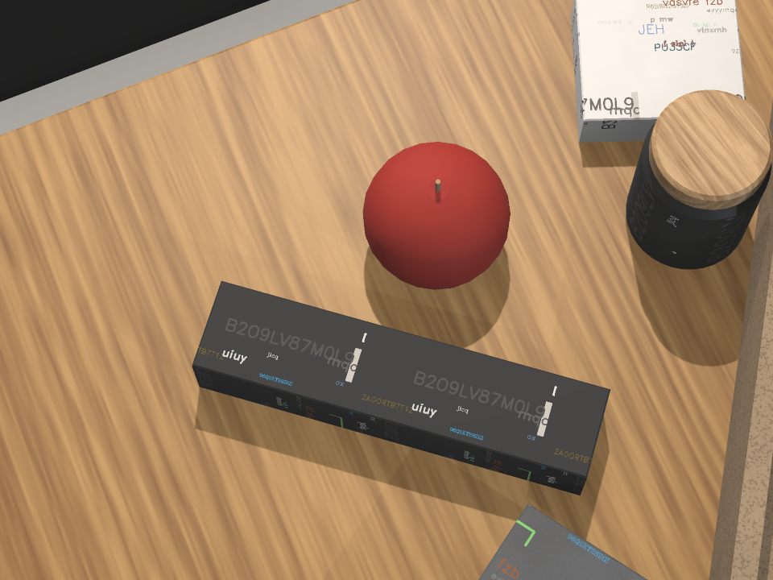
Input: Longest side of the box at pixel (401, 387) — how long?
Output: approximately 20 cm
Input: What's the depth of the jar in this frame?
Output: approximately 88.8 cm
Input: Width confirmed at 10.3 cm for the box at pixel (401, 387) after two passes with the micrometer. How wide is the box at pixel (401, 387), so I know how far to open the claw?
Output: 10.3 cm
